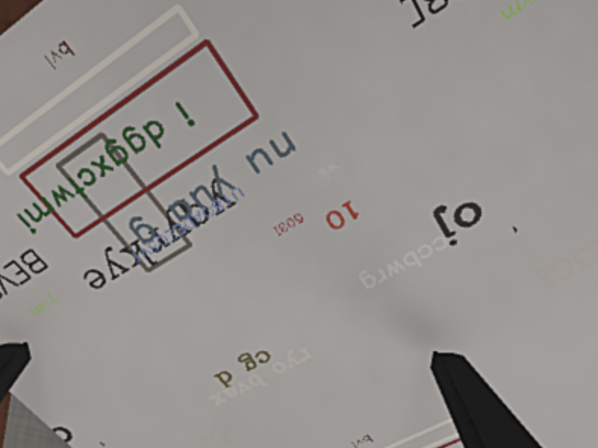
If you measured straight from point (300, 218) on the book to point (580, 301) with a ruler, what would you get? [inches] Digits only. 2.7
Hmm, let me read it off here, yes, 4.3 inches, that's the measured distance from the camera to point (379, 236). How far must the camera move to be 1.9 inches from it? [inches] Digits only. 2.4
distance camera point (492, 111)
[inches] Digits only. 3.9
